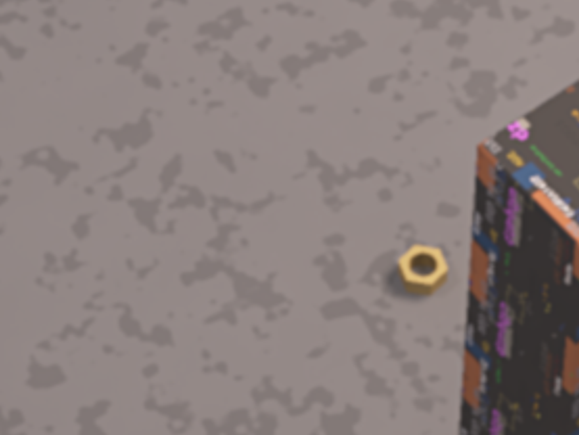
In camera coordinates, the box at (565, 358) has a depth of 1.27 m.
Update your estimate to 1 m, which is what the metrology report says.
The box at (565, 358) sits 1 m from the camera.
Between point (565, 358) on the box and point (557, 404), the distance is 0.02 m.
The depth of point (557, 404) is 1.02 m.
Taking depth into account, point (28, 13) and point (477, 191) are 0.23 m apart.
